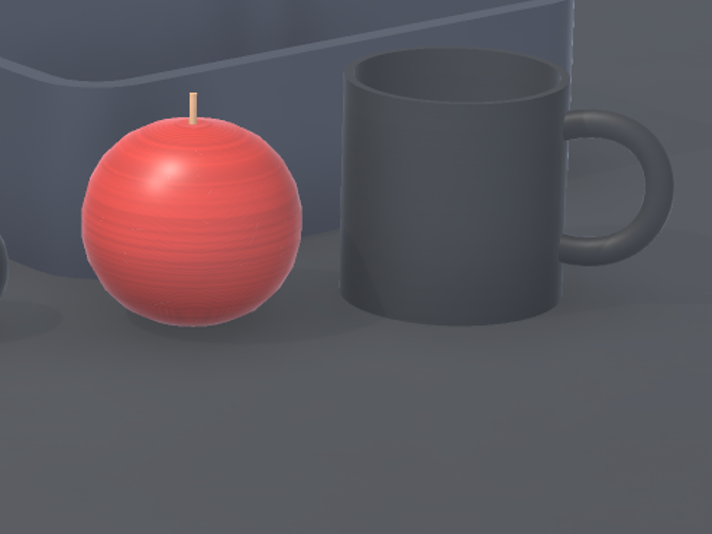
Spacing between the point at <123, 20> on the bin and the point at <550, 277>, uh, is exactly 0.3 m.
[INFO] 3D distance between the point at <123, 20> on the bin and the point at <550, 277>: 0.3 m
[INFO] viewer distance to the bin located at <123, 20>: 1.65 m
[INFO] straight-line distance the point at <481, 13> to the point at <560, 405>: 0.24 m
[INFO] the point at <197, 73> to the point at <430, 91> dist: 0.08 m
